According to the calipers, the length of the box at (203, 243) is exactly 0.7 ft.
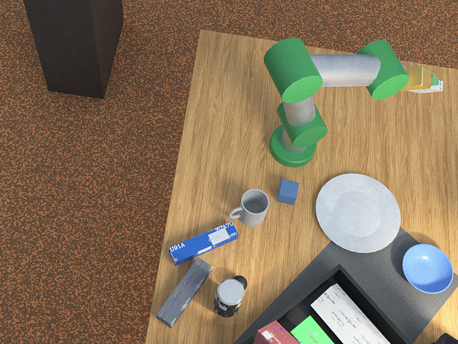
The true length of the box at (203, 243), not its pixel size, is 0.7 ft.
